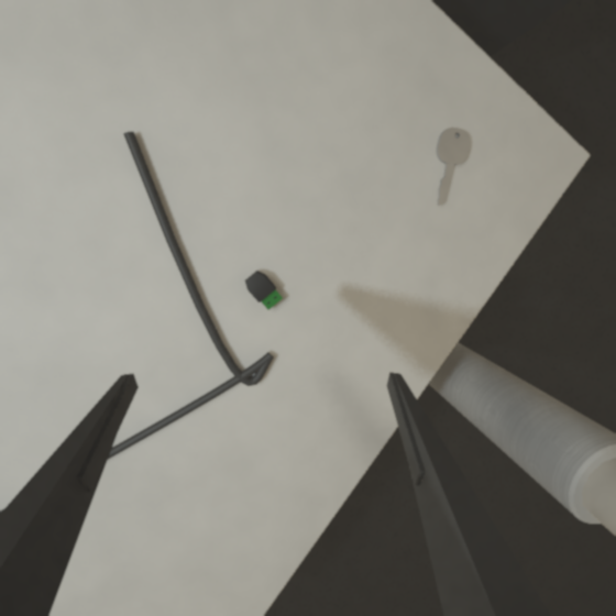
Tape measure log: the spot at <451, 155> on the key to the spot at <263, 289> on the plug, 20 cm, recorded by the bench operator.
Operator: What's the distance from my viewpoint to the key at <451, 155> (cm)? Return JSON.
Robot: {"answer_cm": 31.1}
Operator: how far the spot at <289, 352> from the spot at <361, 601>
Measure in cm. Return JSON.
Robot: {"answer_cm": 194.8}
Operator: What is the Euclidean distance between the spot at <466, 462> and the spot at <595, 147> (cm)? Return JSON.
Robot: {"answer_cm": 138.1}
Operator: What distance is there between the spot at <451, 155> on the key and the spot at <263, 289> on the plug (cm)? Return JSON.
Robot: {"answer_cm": 20}
